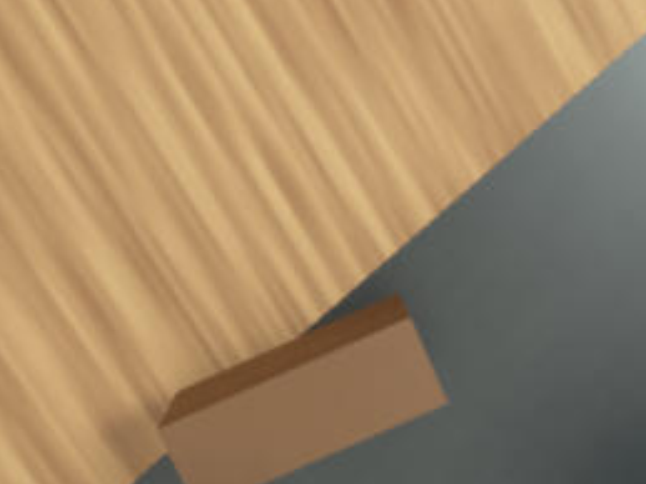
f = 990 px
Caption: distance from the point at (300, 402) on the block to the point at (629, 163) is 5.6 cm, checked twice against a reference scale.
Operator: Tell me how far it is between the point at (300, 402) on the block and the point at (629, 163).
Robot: 5.6 cm
